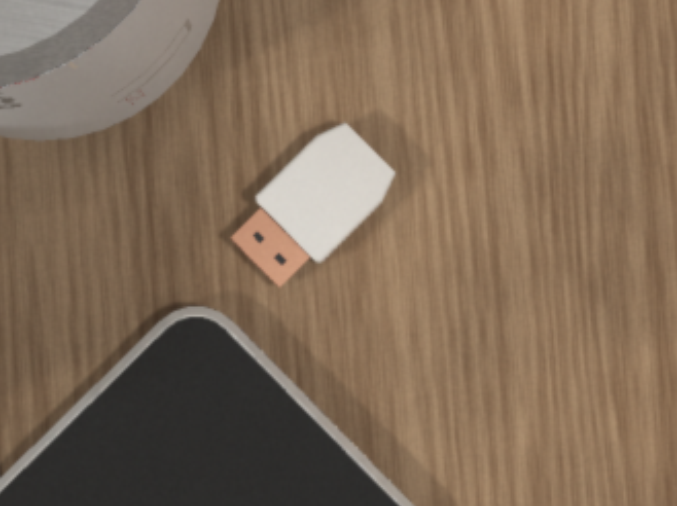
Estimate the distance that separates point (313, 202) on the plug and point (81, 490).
7.4 centimetres
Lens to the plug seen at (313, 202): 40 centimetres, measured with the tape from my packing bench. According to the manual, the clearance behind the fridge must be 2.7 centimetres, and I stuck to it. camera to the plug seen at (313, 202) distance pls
40 centimetres
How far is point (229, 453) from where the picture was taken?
39.9 centimetres
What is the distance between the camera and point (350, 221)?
40 centimetres
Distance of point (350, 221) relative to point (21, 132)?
6.2 centimetres
